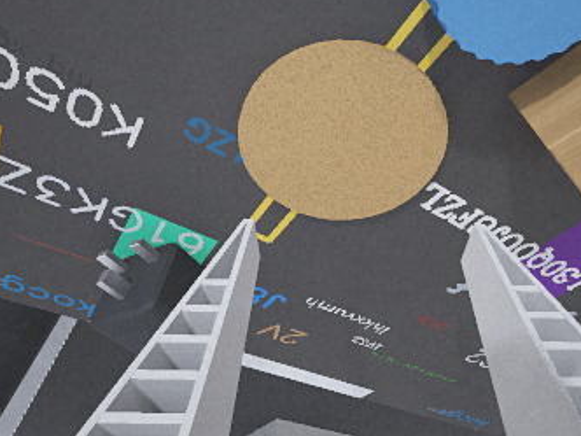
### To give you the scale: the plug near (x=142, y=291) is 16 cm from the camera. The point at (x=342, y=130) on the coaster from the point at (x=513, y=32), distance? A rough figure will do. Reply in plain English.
6 cm

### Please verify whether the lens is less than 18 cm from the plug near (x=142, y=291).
Yes

